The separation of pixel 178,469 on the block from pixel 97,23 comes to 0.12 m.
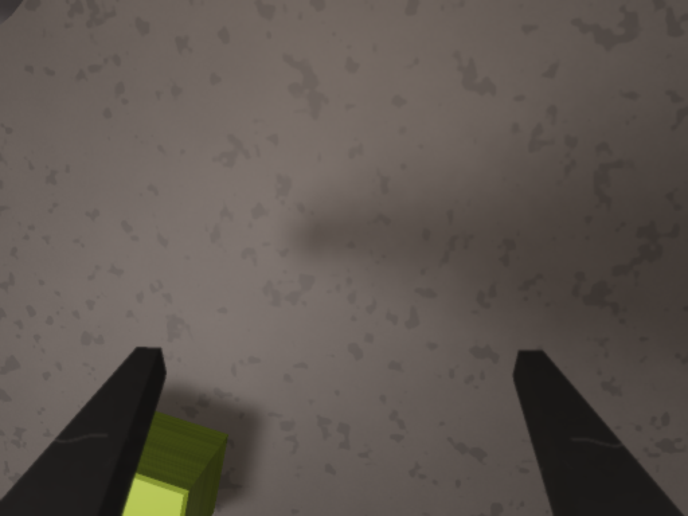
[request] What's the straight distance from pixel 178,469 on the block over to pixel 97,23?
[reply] Straight line: 0.12 m.
